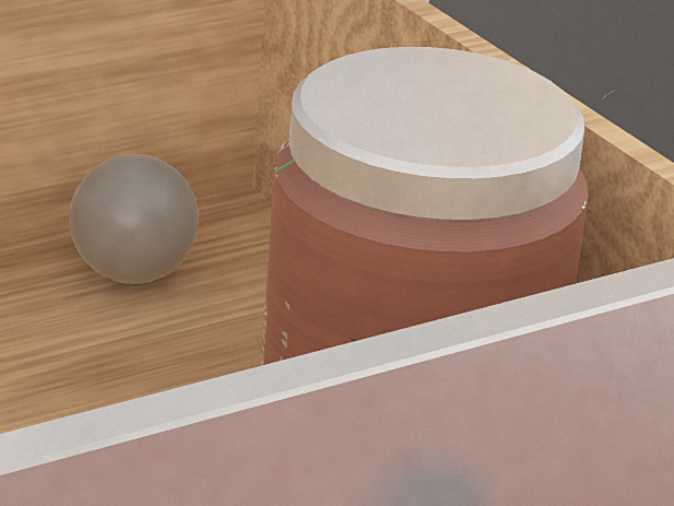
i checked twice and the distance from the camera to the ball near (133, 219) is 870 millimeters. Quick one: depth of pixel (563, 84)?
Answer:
Roughly 1510 millimeters.
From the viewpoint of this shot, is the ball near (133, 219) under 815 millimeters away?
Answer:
No.
